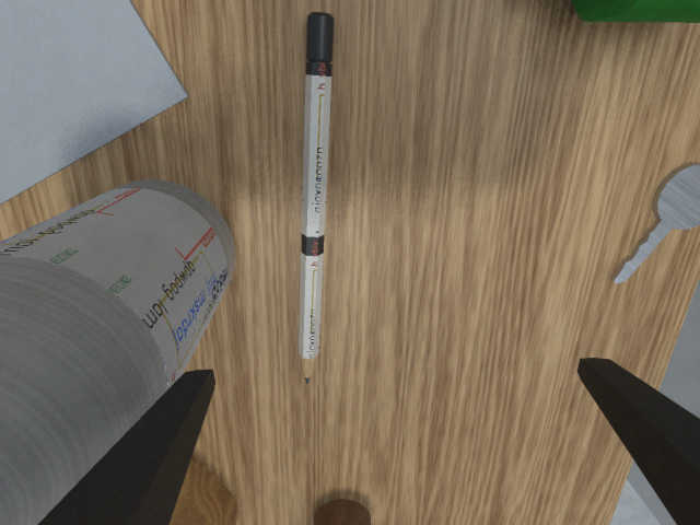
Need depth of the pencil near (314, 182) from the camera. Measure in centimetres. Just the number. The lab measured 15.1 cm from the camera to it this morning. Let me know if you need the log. 15.1
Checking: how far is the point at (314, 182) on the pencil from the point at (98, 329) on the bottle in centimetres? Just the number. 8.8
